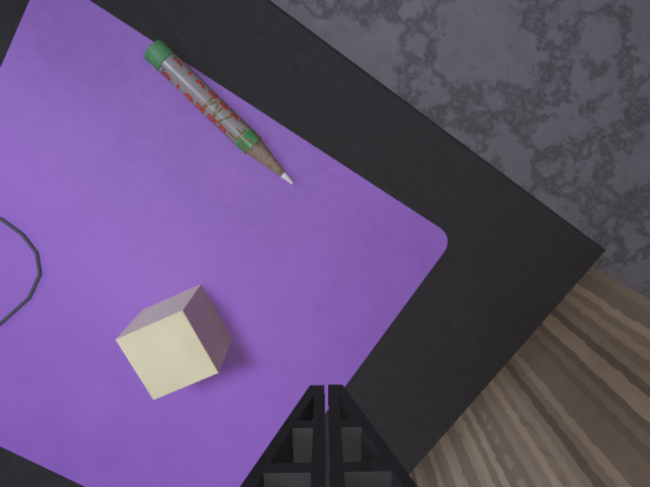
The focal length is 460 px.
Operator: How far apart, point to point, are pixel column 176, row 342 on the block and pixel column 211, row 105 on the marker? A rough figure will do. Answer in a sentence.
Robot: Between pixel column 176, row 342 on the block and pixel column 211, row 105 on the marker, the distance is 18 centimetres.
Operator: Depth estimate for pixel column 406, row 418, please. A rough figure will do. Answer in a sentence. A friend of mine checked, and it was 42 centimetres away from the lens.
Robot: The z-distance from the camera to pixel column 406, row 418 is 42 centimetres.
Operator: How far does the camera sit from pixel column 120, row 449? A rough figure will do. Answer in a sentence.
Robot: The distance between the lens and pixel column 120, row 449 is 42 centimetres.
